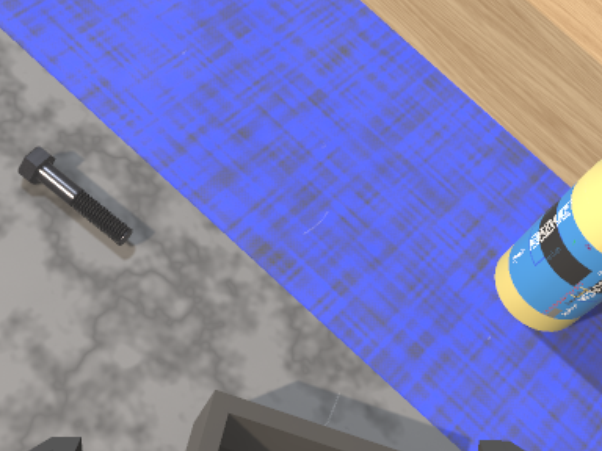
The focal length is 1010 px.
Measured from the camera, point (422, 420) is 46.6 cm away.
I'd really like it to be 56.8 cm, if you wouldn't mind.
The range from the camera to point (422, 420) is 46.6 cm.
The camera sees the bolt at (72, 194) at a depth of 45.5 cm.
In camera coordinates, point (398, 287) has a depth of 49.9 cm.
